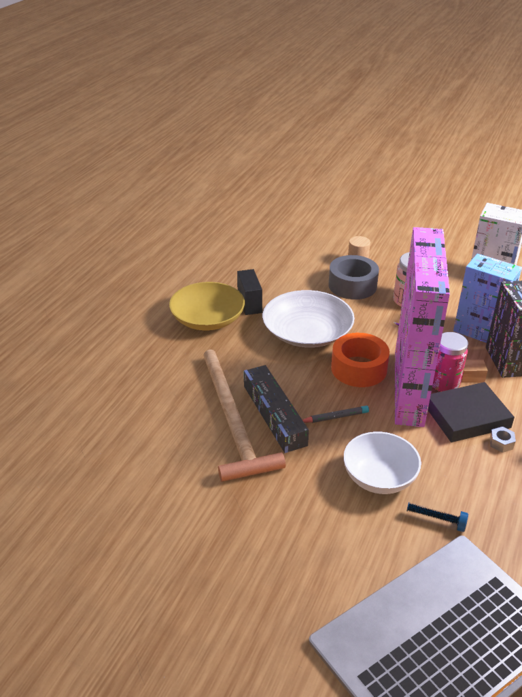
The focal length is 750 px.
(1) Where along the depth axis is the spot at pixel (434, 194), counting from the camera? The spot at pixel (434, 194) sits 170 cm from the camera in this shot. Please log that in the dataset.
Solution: I'll go with the given 170 cm.
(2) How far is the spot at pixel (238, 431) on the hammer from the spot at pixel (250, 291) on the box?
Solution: Straight line: 31.5 cm.
